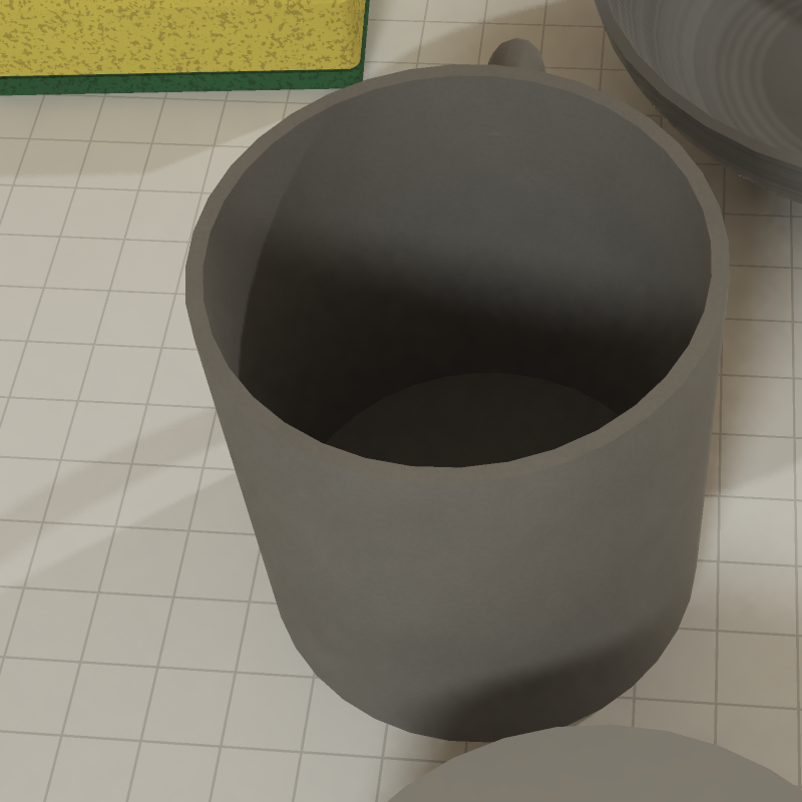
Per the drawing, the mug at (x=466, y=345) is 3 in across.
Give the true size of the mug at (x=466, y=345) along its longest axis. 4 in.
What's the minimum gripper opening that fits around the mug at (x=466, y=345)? 3 in
